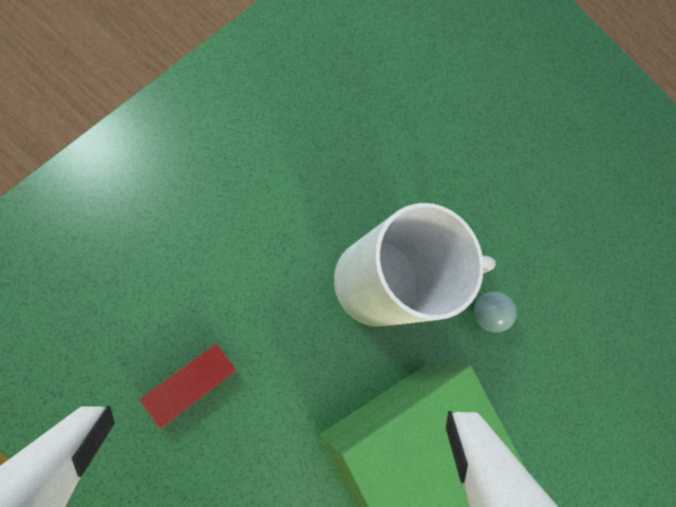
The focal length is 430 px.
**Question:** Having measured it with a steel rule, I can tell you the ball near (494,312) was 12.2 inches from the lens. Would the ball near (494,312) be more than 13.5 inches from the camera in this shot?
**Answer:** No.

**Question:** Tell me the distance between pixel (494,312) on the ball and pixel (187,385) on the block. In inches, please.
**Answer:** Approximately 8.4 inches.

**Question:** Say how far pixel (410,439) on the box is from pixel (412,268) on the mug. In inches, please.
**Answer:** Approximately 5 inches.

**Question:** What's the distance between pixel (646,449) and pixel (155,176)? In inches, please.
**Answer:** Approximately 17.4 inches.

